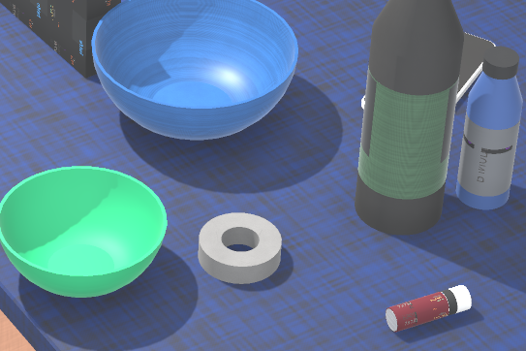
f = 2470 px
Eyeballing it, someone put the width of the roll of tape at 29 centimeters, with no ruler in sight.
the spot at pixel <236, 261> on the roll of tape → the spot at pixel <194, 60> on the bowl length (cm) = 29
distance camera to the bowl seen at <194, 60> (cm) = 227
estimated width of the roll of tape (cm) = 7
